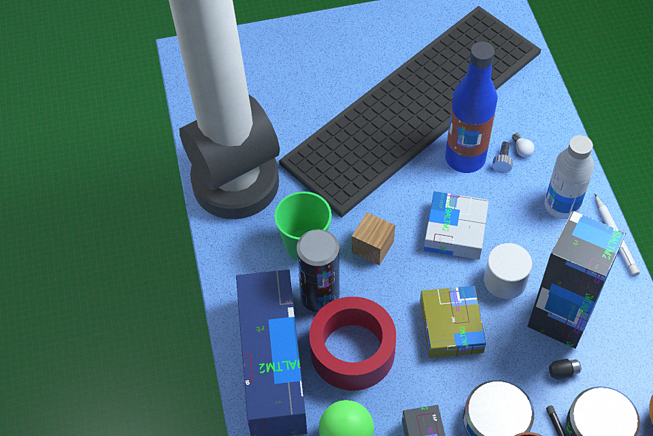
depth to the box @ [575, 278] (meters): 1.3
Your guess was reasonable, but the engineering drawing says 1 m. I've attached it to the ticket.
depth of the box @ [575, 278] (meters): 1
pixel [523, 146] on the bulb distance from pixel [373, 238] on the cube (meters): 0.2
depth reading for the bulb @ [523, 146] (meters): 1.2
